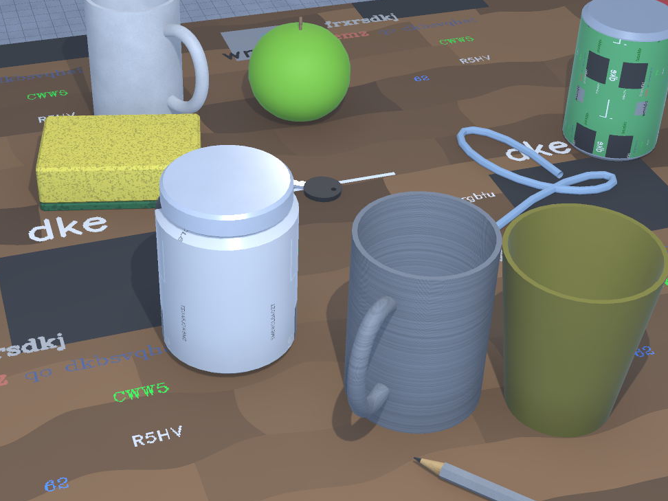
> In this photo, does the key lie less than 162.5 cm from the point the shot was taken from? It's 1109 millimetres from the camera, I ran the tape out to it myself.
yes
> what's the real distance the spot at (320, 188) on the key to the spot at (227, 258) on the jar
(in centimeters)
27.9
